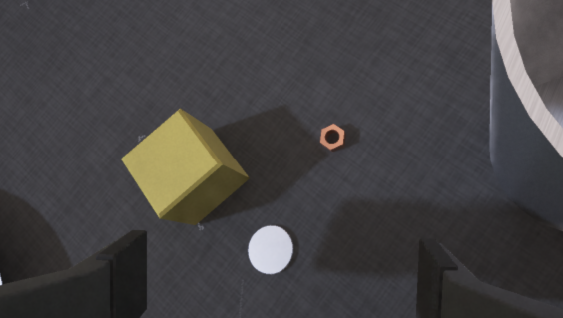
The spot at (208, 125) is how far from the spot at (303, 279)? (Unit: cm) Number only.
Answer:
8.2
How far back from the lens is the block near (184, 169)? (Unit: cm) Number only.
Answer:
17.5
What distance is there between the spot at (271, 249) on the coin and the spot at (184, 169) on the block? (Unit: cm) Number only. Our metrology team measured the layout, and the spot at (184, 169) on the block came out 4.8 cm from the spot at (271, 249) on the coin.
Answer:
4.8
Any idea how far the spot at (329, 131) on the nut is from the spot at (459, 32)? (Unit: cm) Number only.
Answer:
7
